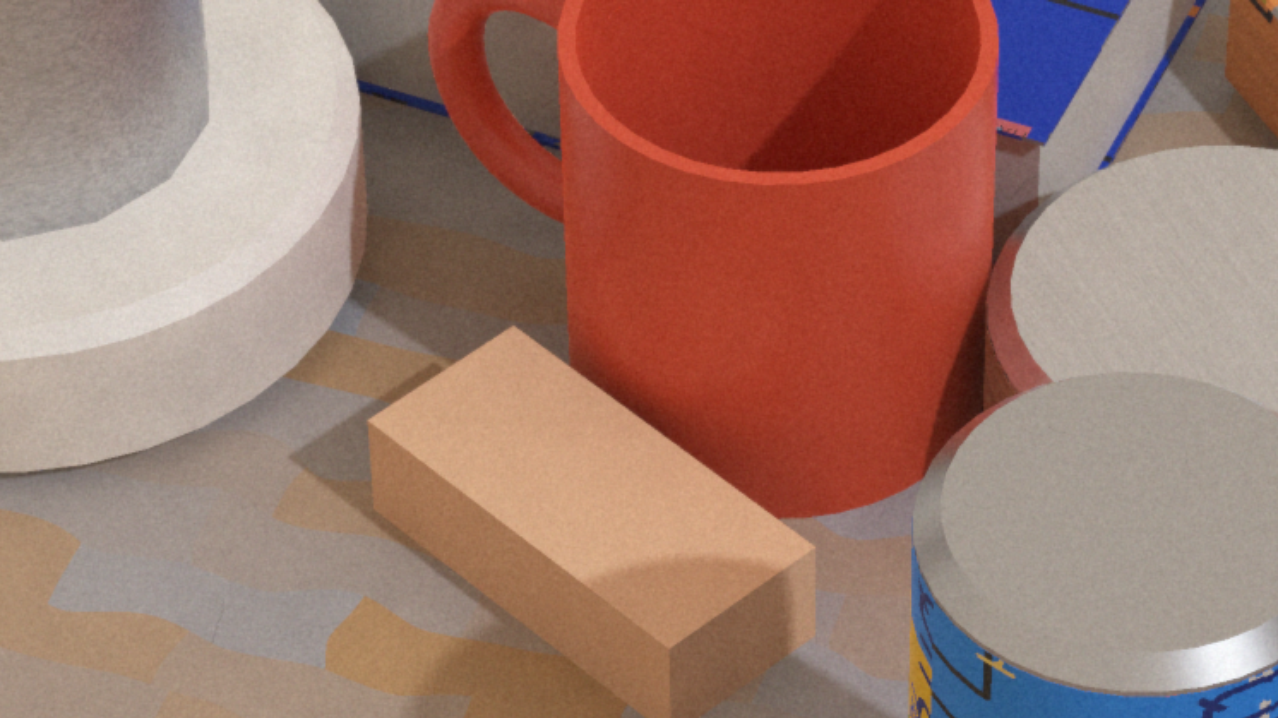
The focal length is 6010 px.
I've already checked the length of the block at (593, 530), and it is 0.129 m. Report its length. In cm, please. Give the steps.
Real span = 12.9 cm (given)
No estimate is needed, so the answer is 12.9 cm.
